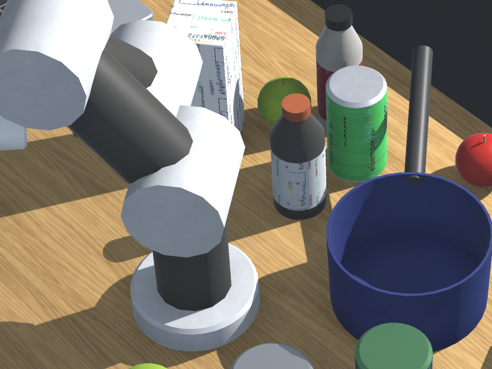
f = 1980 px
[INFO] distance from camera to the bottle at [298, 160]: 2.08 metres.
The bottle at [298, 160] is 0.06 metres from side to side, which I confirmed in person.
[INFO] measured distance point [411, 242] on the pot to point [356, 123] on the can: 0.15 metres.
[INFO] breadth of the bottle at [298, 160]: 0.06 metres.
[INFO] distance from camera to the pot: 2.2 metres.
